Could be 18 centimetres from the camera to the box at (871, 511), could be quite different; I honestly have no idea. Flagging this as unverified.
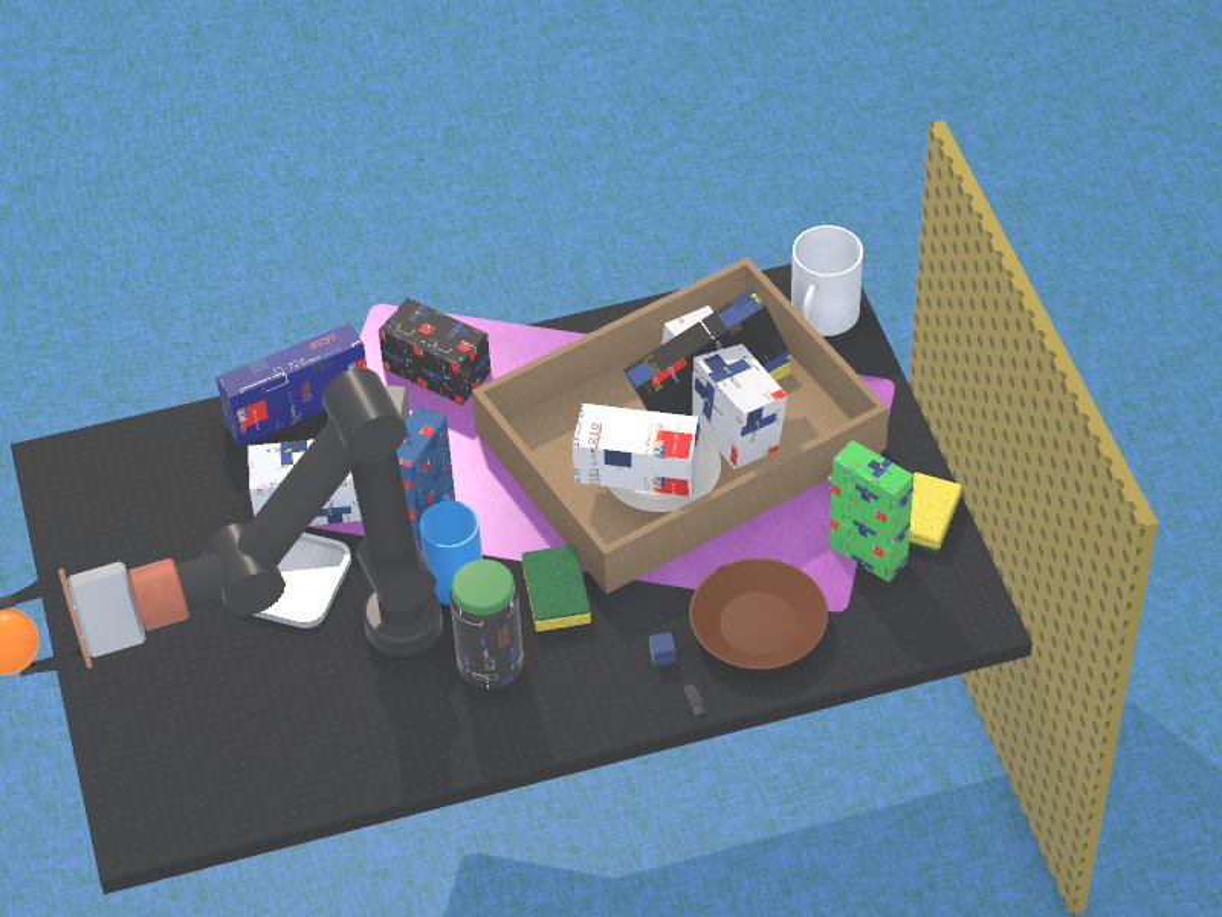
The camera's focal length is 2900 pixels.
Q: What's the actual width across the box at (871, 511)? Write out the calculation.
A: Depth: about 332.6 cm
Edges: (832, 508), (911, 514)
Size in pixels = sqrt((911 - 832)^2 + (514 - 508)^2) = 79 px
Actual size = depth * size in pixels / focal length = 332.6 * 79 / 2900 = 9.1 cm
